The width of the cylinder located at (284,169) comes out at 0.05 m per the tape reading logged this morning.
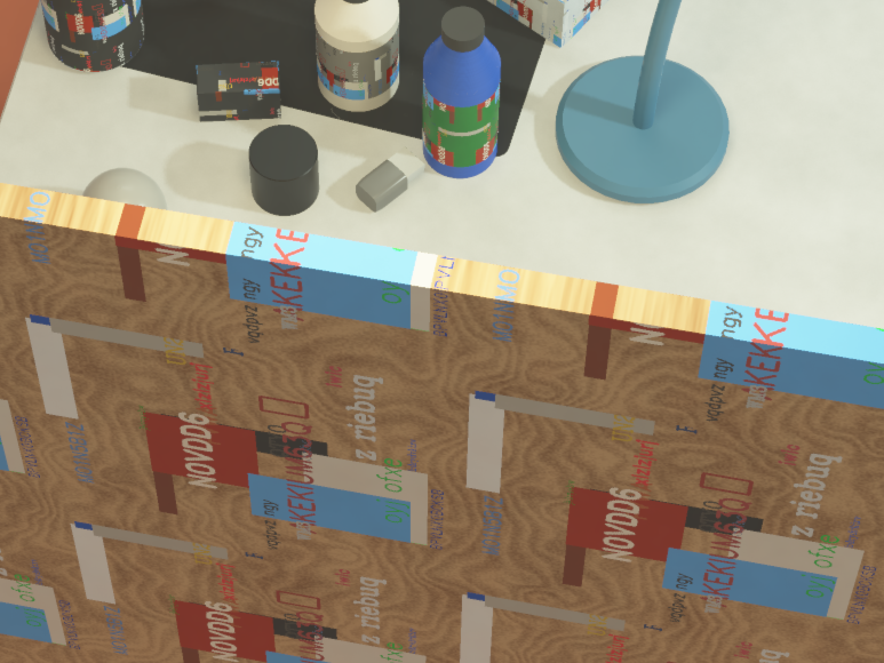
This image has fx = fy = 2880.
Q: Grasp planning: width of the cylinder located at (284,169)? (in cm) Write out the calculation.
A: Physical size = 5.0 cm (from the question)
So the width is 5.0 cm.
